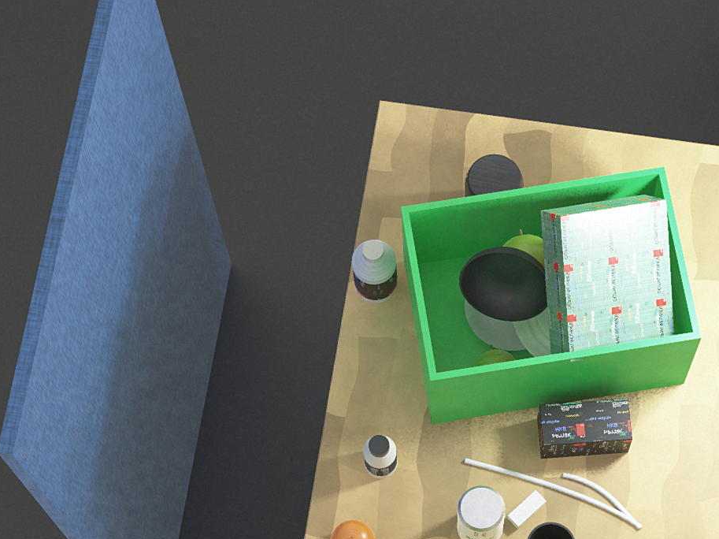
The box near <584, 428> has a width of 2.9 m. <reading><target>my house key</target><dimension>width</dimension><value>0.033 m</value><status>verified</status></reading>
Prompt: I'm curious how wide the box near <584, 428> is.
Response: 2.9 m can't be right. It looks like about 0.08 m.

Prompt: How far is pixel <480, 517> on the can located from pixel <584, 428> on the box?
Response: 0.21 m

